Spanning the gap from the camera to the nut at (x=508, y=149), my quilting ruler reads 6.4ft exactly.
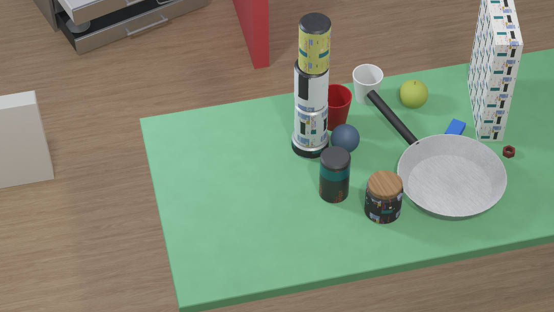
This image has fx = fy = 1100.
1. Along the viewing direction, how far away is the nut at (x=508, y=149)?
6.4ft
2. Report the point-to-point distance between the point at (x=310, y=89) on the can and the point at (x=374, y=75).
0.8ft
